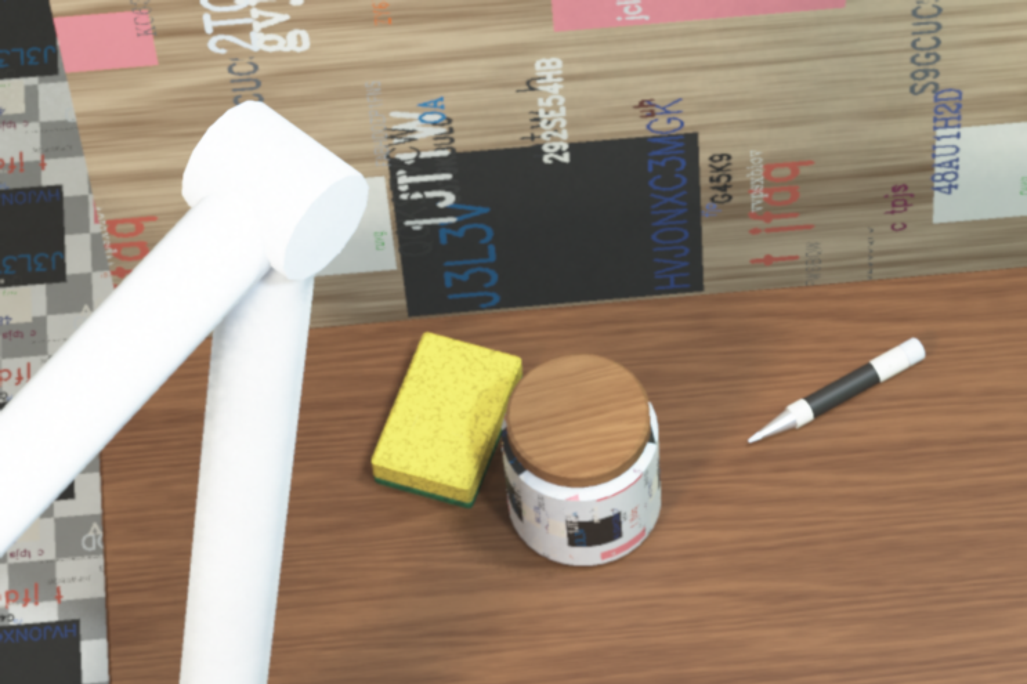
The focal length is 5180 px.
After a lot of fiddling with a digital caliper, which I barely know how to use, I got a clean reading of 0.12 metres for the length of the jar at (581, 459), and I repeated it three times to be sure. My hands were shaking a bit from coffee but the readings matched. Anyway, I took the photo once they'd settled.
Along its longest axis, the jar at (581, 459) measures 0.12 metres.
